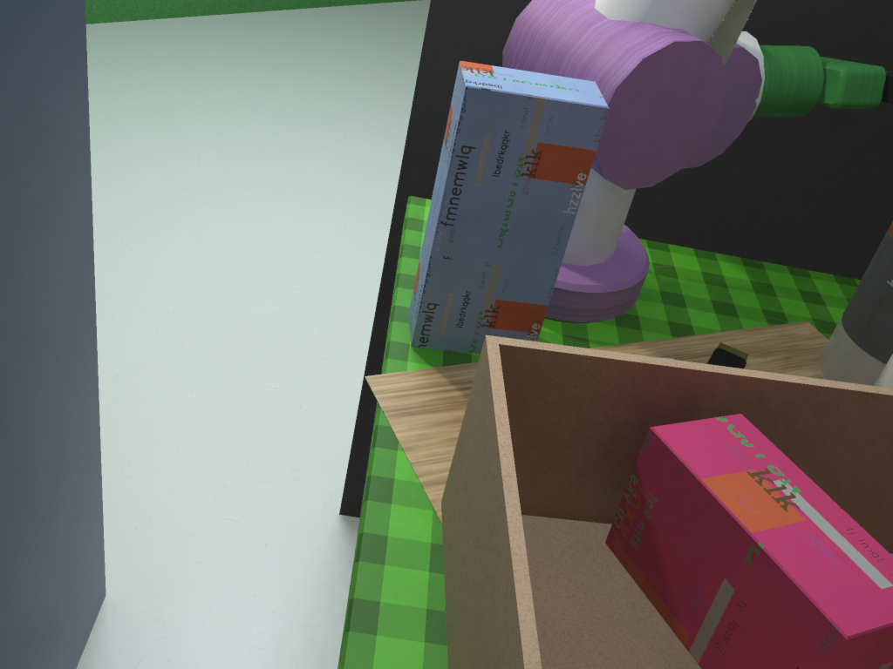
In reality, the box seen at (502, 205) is 90 millimeters wide.
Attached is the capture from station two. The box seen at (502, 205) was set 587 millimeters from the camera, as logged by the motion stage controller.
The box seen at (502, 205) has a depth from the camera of 587 millimeters.
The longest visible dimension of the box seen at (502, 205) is 192 millimeters.
